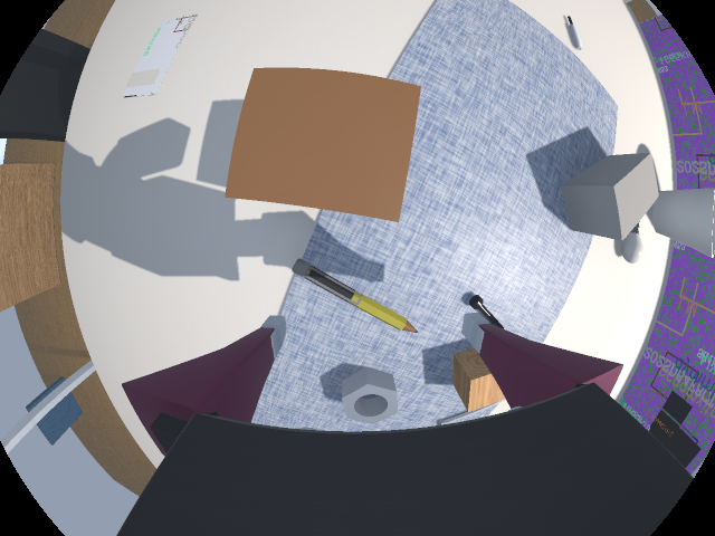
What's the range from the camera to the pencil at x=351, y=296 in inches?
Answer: Roughly 5.9 inches from the viewpoint.
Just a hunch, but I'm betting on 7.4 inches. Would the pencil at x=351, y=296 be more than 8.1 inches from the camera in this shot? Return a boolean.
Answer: False
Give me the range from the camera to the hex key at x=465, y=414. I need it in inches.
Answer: That's 7.3 inches.
